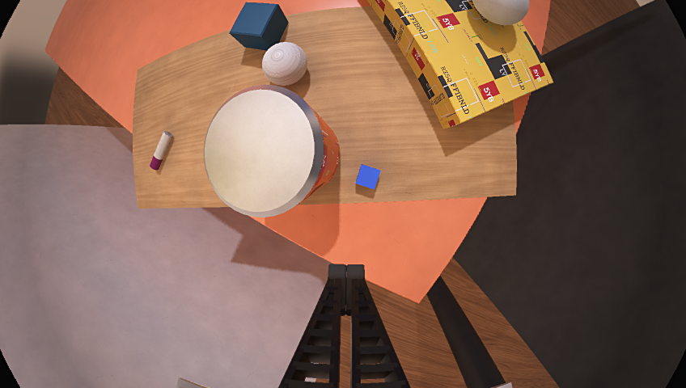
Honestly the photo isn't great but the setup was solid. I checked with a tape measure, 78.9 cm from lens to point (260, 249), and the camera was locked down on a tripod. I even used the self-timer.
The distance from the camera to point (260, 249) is 78.9 cm.
